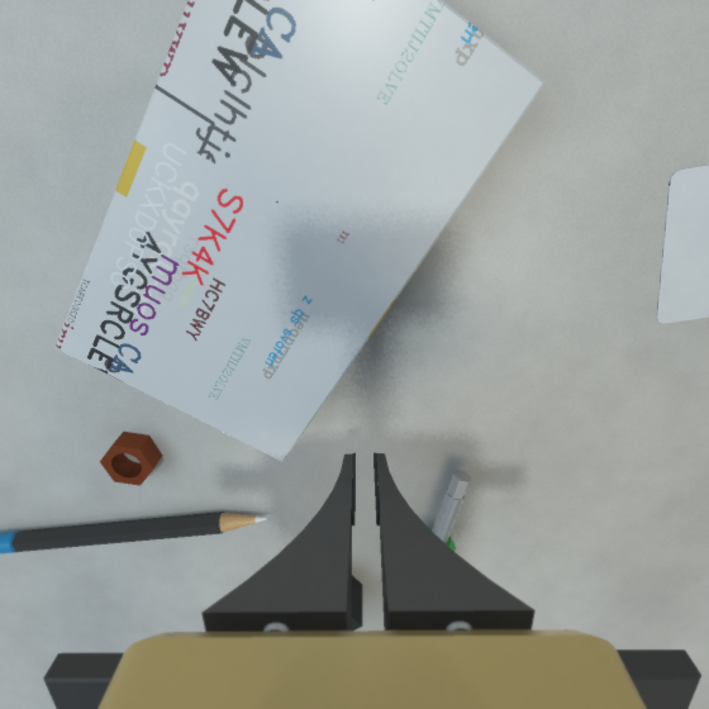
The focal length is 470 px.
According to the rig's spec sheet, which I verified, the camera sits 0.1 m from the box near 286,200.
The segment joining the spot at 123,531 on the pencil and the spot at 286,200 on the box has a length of 0.127 m.
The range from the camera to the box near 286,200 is 0.1 m.
